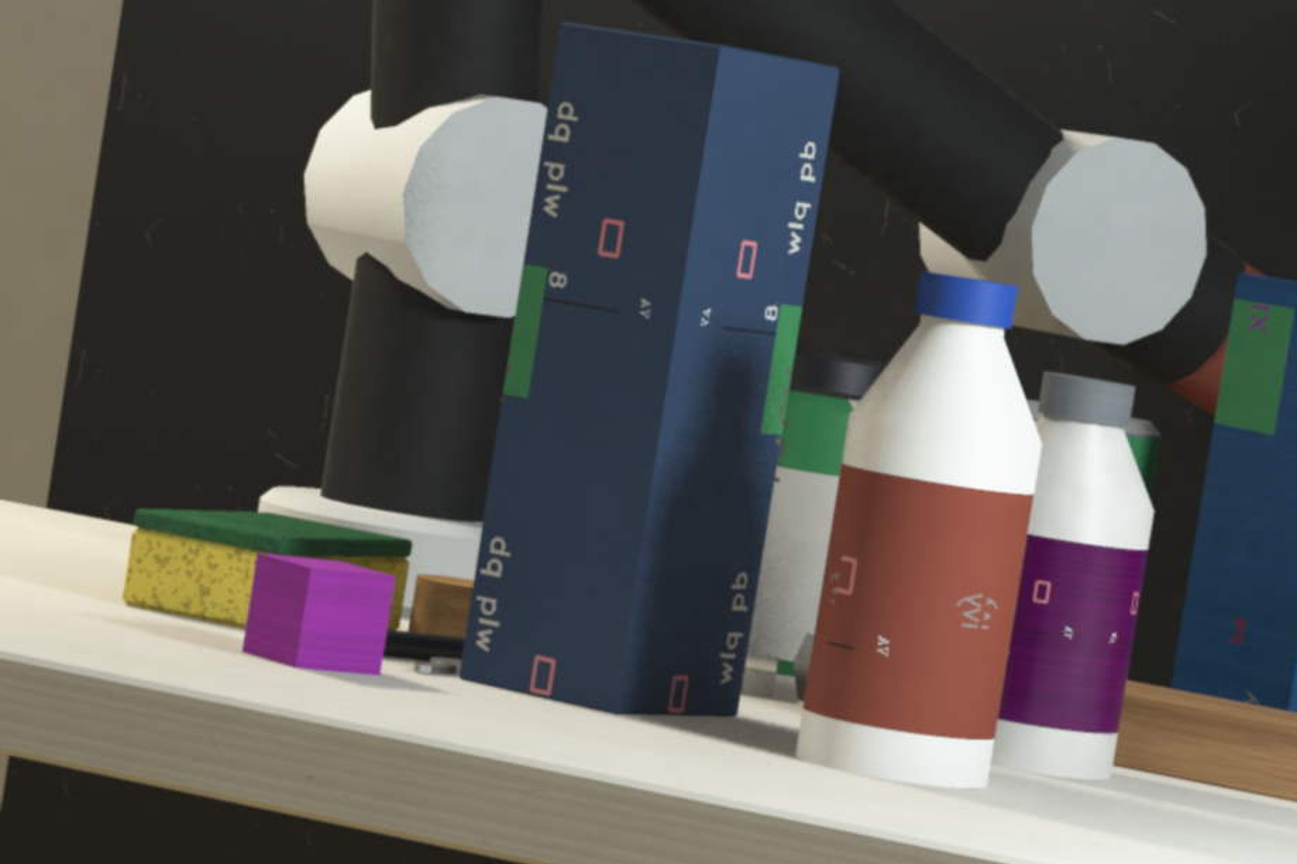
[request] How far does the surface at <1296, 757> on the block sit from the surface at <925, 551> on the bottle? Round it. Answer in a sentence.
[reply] They're about 20 cm apart.
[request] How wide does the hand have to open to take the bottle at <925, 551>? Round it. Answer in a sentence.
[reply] It's about 6 cm across.
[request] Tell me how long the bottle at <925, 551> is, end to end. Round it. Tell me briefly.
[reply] close to 15 cm
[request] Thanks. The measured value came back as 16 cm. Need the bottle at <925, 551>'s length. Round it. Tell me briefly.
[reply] 16 cm.
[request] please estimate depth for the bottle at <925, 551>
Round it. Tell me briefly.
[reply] Depth: 184 cm.
